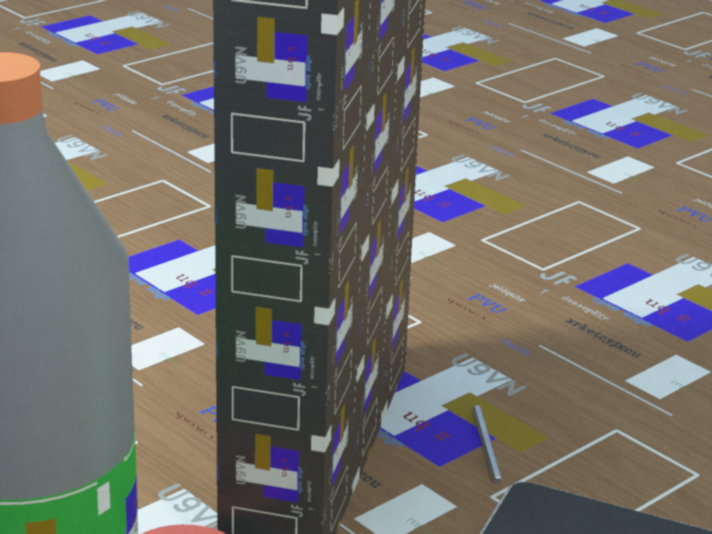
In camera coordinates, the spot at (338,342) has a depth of 790 millimeters.
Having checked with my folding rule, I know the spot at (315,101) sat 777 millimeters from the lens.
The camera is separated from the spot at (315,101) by 777 millimeters.
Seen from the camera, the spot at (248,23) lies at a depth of 767 millimeters.
